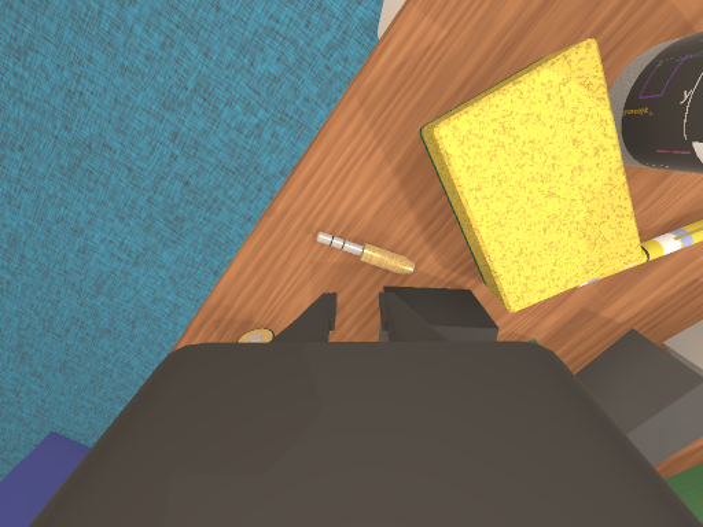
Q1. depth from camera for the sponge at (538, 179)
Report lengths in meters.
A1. 0.148 m.

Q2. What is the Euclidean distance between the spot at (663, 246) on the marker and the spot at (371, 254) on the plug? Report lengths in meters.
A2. 0.177 m.

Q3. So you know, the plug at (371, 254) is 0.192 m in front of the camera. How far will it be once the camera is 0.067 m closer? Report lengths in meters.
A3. 0.125 m.

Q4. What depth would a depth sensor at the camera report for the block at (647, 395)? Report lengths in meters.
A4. 0.194 m.

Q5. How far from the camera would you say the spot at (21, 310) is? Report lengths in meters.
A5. 1.196 m.

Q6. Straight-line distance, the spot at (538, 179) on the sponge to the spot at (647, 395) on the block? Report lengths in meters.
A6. 0.162 m.

